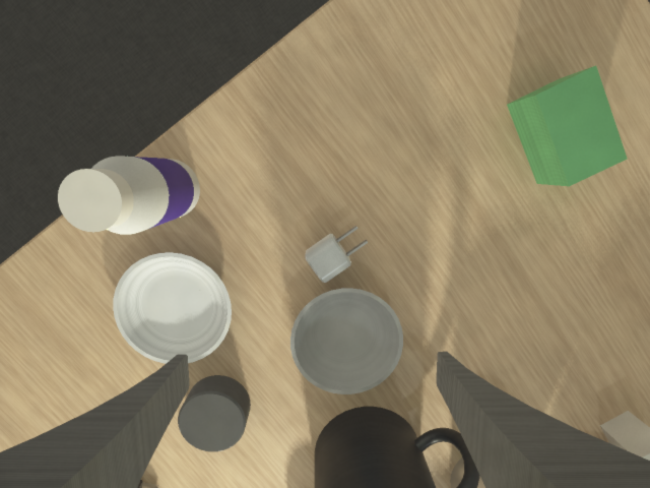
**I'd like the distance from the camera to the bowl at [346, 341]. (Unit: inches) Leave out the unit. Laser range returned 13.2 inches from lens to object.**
13.2

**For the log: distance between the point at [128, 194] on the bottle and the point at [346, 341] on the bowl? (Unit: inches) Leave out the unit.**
7.9

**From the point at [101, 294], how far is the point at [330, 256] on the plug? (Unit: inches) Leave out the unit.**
7.4

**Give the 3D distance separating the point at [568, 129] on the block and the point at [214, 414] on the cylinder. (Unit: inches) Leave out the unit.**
12.9

